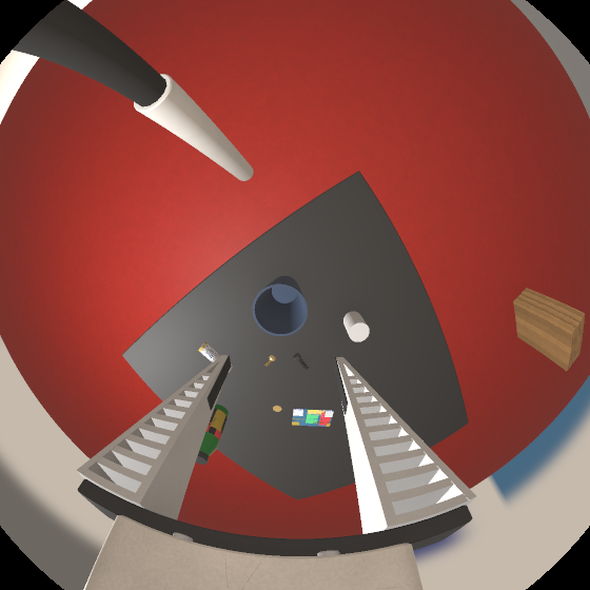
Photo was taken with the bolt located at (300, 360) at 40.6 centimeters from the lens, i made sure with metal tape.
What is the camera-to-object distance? 40.6 centimeters
